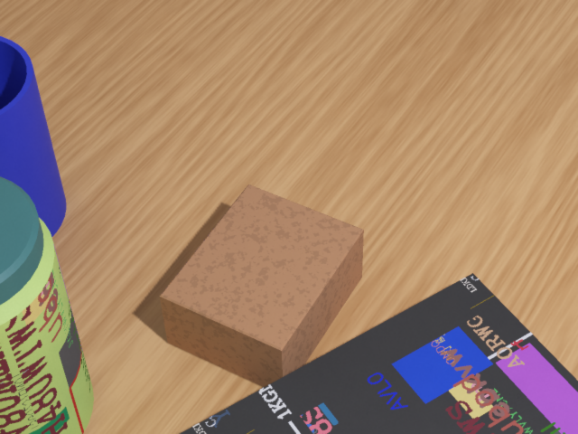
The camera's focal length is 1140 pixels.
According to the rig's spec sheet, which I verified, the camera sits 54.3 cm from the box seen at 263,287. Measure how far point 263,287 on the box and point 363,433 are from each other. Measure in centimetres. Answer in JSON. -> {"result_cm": 8.6}
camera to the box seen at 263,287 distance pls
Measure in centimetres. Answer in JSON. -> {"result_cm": 54.3}
